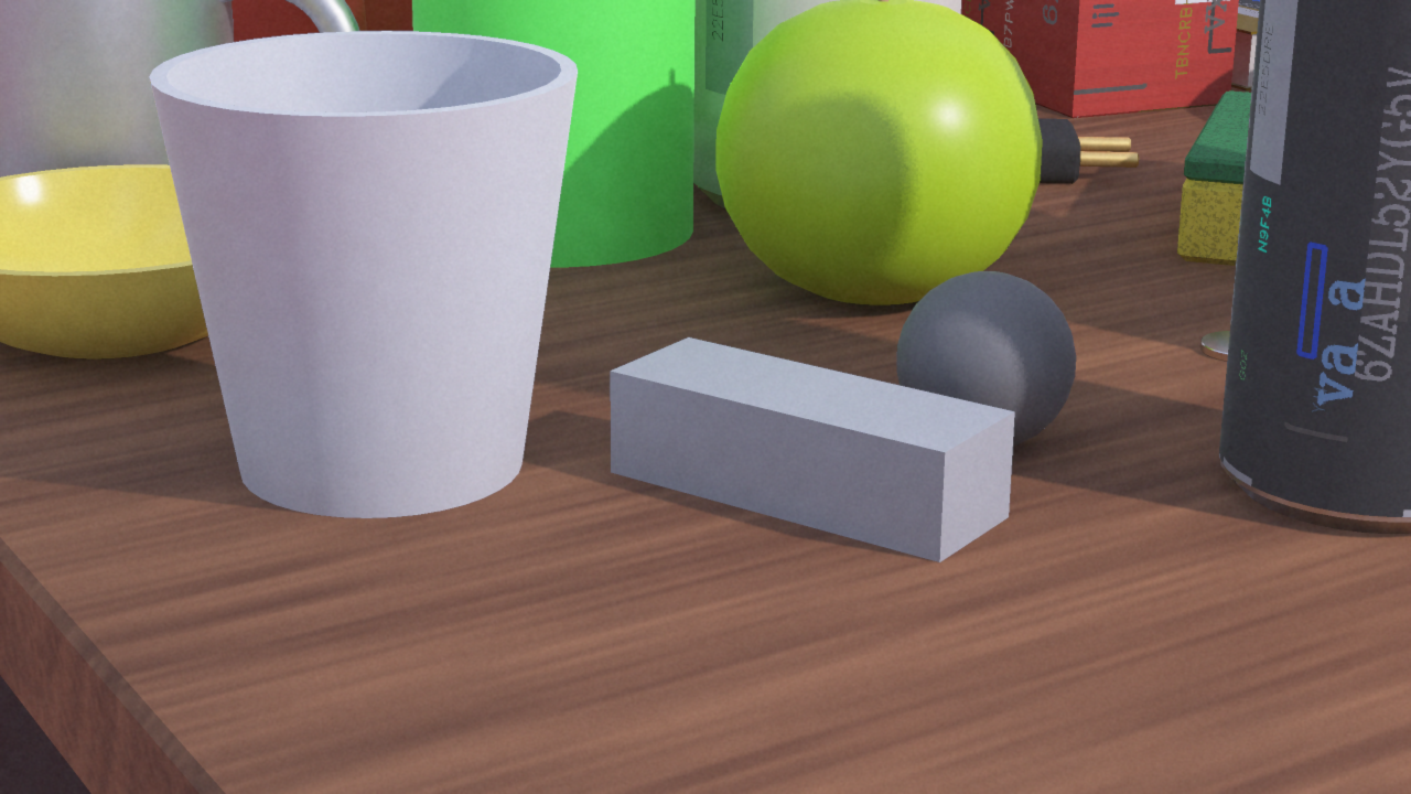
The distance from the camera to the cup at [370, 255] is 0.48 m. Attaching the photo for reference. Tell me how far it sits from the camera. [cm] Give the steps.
Depth = 48.0 cm (as stated)
Answer: 48.0 cm
